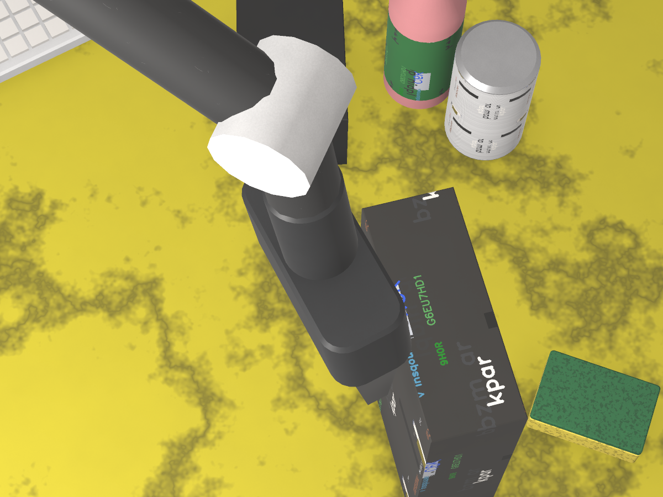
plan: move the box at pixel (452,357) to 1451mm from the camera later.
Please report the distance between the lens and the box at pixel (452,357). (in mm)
About 956mm
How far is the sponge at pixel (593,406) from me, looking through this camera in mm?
About 1145mm
